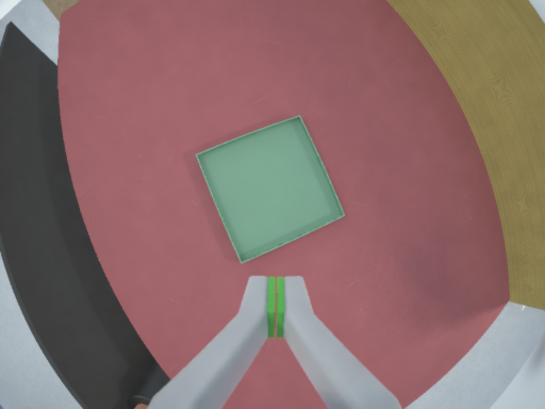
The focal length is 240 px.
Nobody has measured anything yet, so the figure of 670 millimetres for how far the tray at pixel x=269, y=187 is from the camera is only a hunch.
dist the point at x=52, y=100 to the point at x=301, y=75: 820 millimetres.
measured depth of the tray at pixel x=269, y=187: 404 millimetres.
